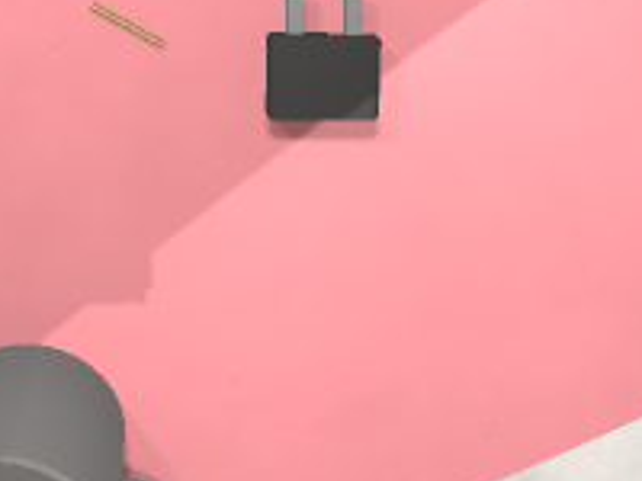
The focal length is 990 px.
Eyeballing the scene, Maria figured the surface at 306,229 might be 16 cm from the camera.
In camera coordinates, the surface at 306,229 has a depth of 40.2 cm.
